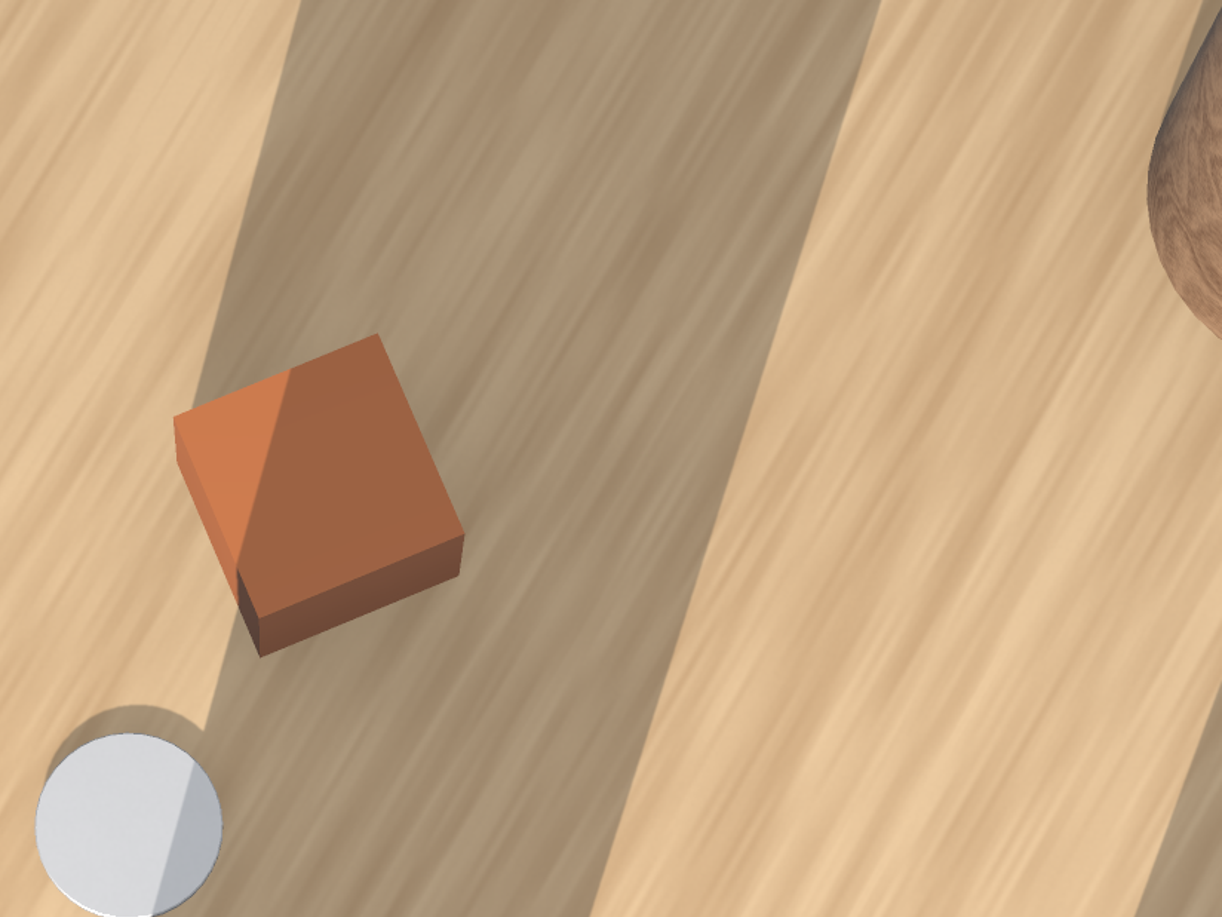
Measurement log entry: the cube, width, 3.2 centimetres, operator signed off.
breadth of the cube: 3.2 centimetres
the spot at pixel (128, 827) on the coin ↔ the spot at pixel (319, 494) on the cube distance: 5.6 centimetres
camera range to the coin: 87.5 centimetres
